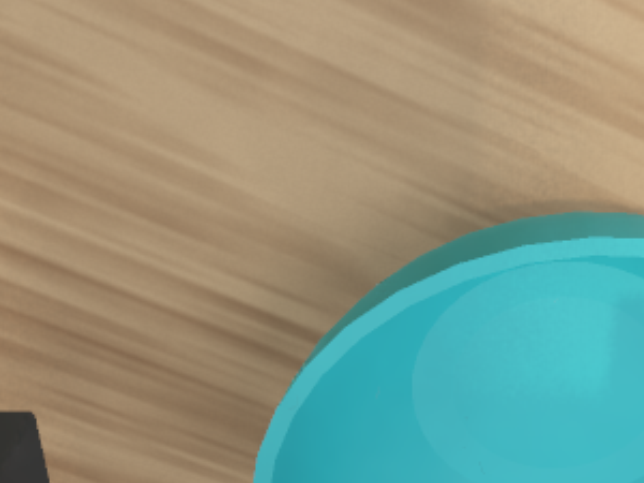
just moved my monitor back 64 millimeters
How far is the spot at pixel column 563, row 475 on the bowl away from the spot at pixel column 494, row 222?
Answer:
63 millimeters
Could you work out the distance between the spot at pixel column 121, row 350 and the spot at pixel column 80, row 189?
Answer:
37 millimeters
